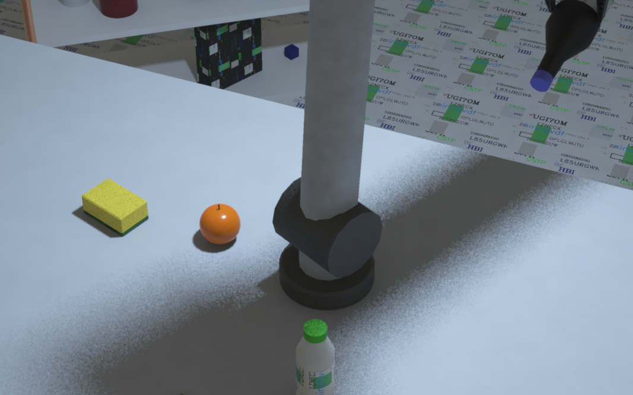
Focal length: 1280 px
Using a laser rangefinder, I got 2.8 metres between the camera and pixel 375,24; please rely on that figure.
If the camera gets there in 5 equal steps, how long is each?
0.56 metres.
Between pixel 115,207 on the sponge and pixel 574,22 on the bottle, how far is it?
~0.59 metres.
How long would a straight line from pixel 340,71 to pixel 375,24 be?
~1.56 metres.
